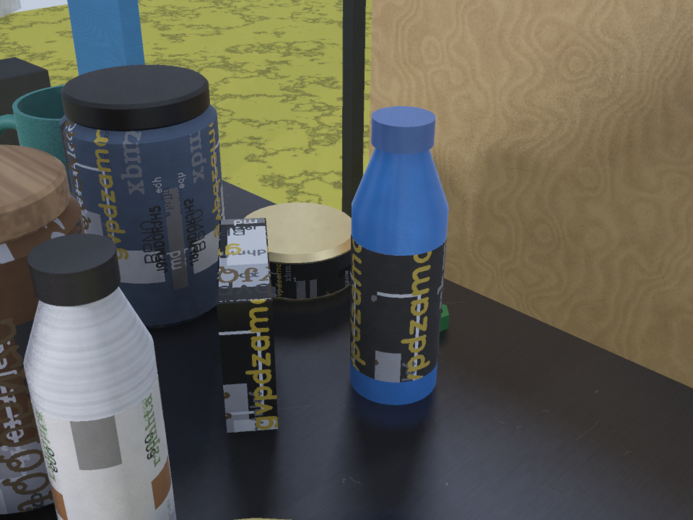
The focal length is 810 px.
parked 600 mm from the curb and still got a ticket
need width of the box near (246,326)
approximately 26 mm

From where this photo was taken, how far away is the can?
approximately 510 mm

